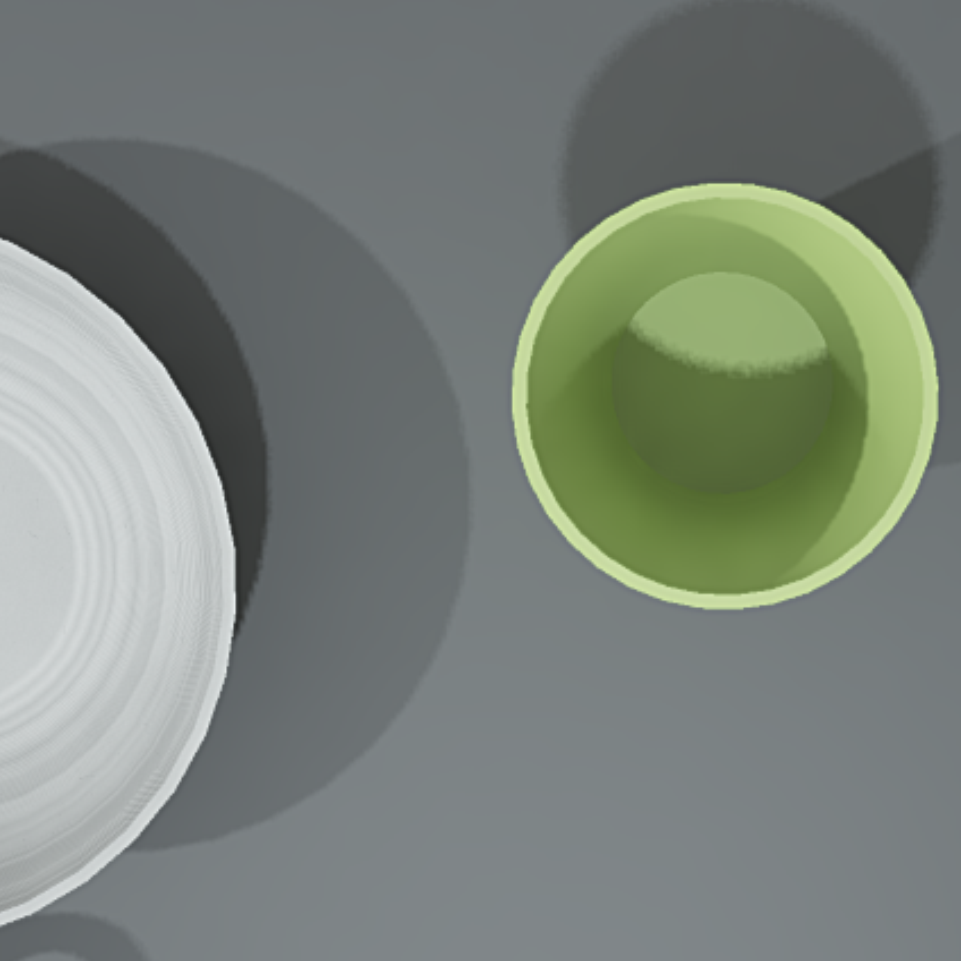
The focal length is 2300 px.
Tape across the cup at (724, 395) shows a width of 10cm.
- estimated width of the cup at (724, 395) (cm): 10
